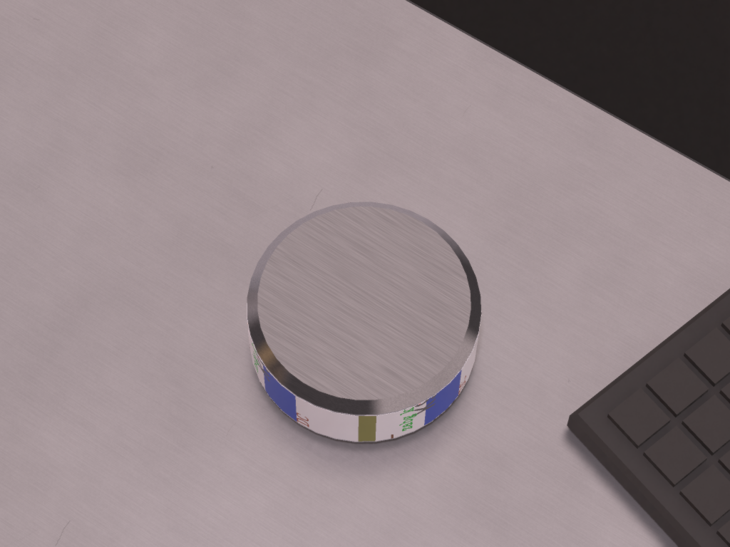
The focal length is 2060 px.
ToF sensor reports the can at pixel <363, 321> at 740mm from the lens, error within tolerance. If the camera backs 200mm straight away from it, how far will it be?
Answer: 940mm
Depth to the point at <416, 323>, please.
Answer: about 740mm
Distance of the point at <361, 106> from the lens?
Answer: about 819mm
